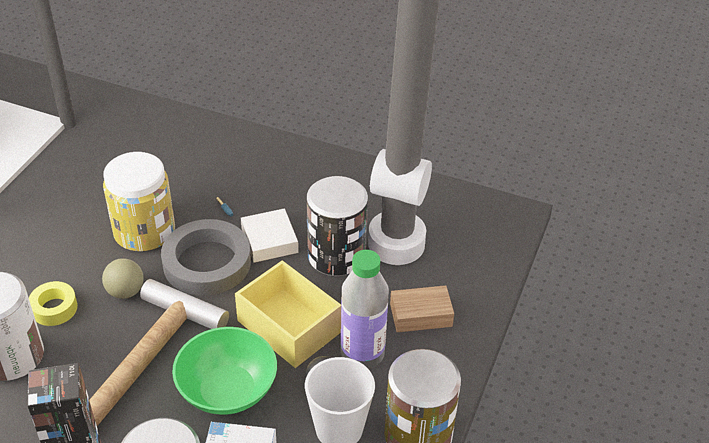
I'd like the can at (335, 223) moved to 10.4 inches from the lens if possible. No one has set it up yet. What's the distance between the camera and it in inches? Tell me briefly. 47 inches, roughly.
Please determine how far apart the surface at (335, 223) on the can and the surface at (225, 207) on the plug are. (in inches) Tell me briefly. Somewhere around 8.2 inches.
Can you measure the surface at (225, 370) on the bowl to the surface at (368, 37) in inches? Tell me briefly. About 70 inches.
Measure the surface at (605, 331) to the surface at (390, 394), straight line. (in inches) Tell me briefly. Around 44.3 inches, point to point.
